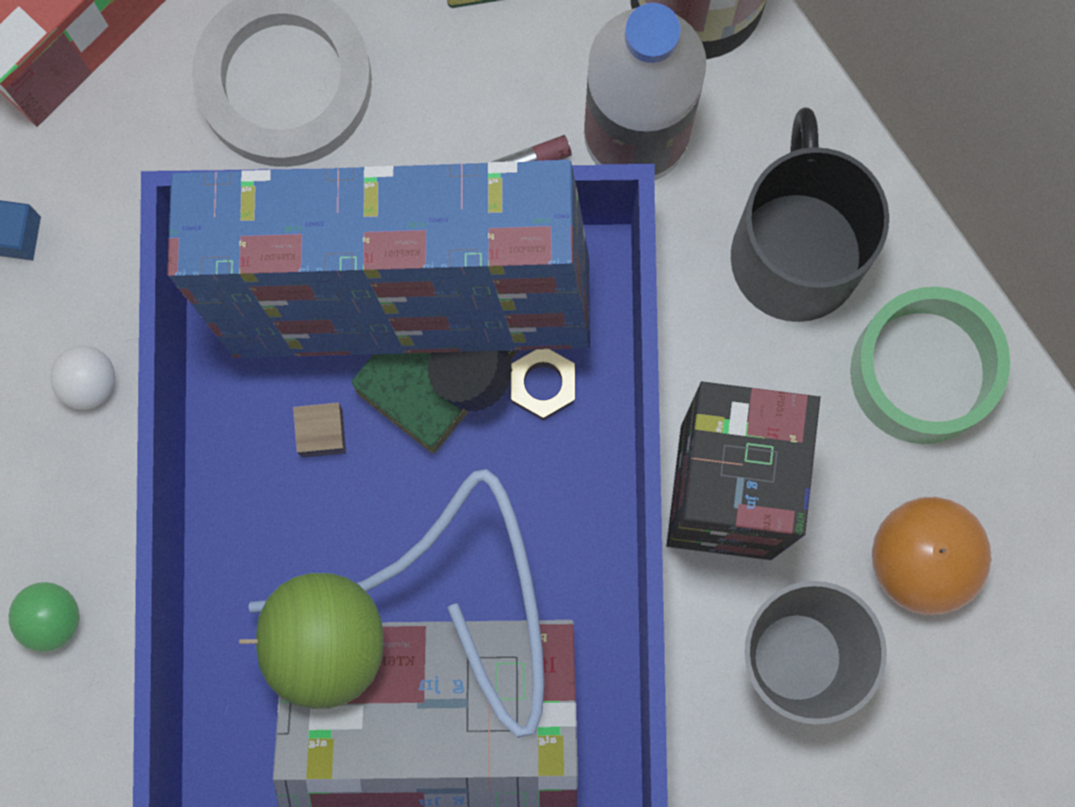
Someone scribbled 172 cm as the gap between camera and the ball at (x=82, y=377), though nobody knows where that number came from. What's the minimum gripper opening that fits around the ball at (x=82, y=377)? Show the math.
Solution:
Depth ≈ 137.5 cm
Edges: (60, 354), (105, 399)
Apparent span = √((105 − 60)² + (399 − 354)²) = 64 px
Focal length ≈ 2230 px
Physical span = depth × apparent span / focal length = 137.5 × 64 / 2230 = 3.9 cm
